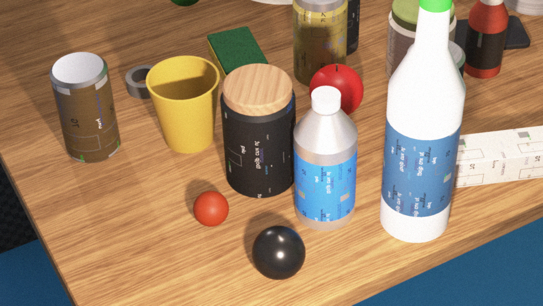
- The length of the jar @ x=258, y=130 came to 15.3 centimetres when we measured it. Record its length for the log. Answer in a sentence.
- The overall length of the jar @ x=258, y=130 works out to 15.3 centimetres.
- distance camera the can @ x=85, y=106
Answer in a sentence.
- The can @ x=85, y=106 has a depth from the camera of 111.8 centimetres.
